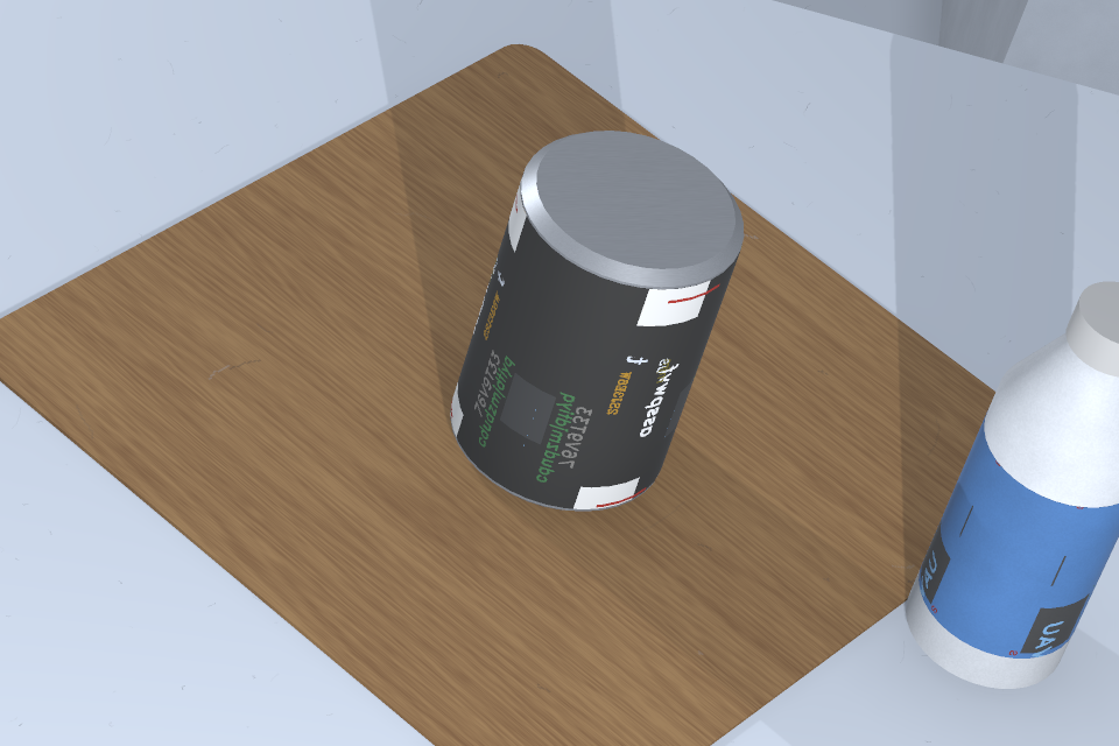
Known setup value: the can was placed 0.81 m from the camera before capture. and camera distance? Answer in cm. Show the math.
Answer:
Depth = 81.0 cm, as given
Answer: 81.0 cm
